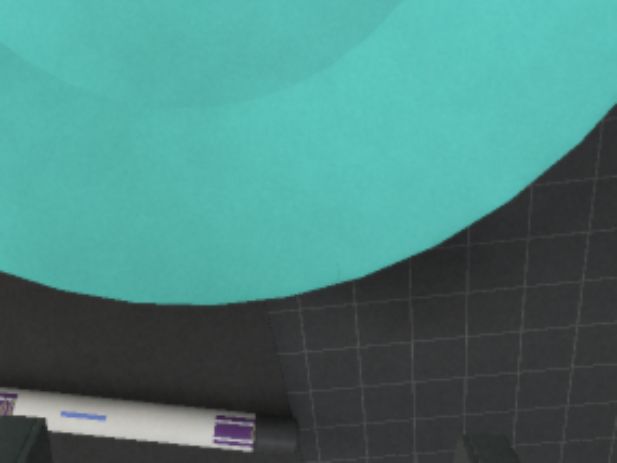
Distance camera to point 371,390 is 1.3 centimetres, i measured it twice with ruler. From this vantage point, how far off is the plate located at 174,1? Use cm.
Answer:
12.2 centimetres
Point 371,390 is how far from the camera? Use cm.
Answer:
It looks closer to 19.3 centimetres, so I'd double-check that 1.3 centimetres.
